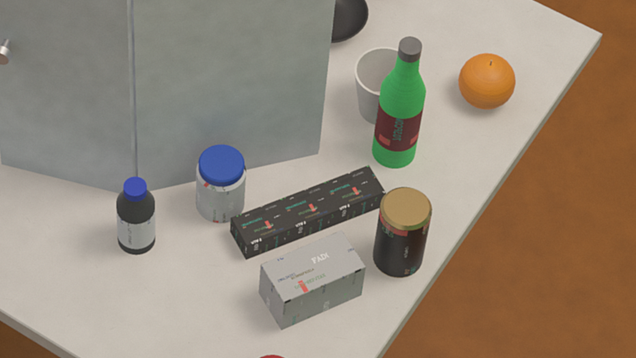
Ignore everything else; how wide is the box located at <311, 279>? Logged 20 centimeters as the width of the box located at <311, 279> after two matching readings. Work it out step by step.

Physical span ≈ 20.0 cm (given)
So the width is 20.0 cm.
